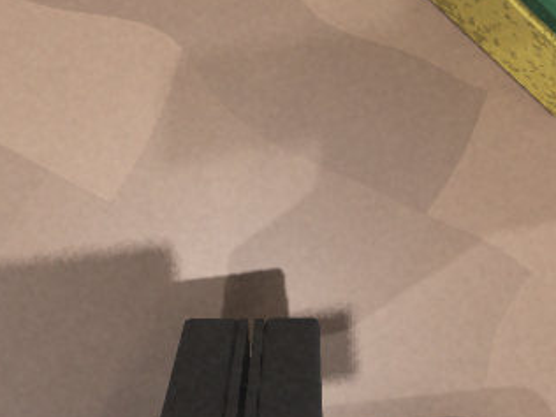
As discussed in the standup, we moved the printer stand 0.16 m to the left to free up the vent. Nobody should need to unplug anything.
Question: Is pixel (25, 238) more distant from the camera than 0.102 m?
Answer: Yes.

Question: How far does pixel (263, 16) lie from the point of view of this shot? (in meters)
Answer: 0.139 m.

